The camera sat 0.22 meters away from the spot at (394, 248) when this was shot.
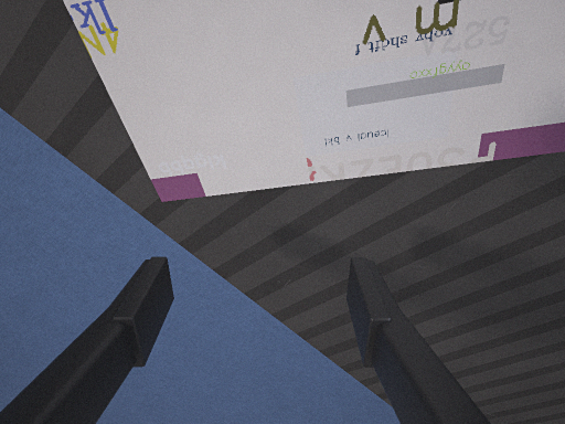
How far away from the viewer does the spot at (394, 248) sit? 0.22 meters
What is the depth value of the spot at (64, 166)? 1.028 meters
